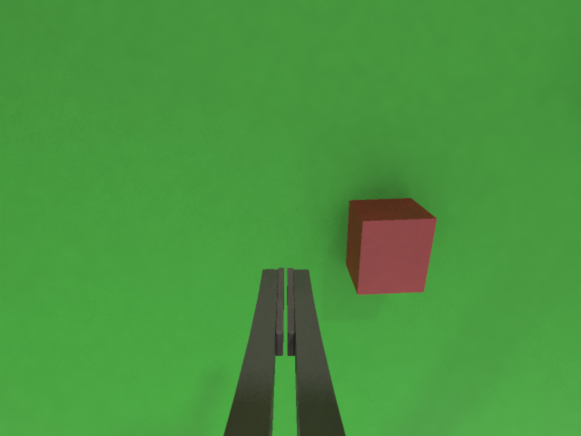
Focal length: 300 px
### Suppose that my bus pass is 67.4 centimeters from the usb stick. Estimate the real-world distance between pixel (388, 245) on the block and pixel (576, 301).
approx 19.7 centimeters

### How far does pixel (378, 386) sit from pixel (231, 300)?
Estimated: 16.4 centimeters.

